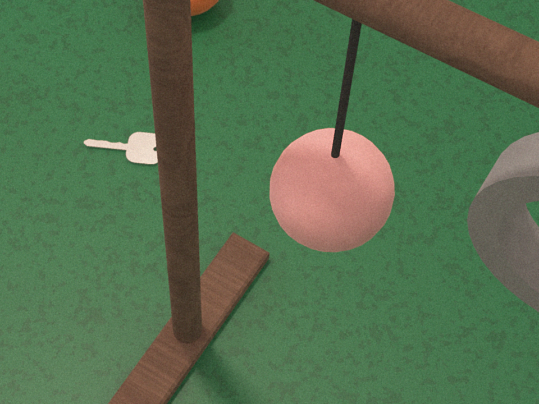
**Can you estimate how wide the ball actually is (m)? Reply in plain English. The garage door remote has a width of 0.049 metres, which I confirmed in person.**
0.054 metres

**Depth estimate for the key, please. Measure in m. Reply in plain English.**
I'd estimate 0.837 metres.

